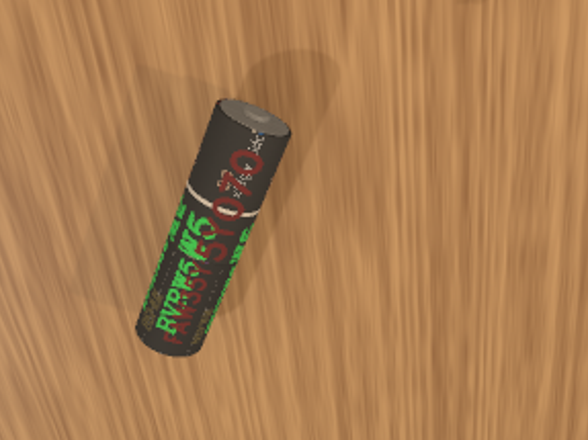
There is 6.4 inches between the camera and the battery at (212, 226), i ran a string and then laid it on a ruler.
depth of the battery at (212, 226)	6.4 inches
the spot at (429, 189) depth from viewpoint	6.9 inches
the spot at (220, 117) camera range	6.1 inches
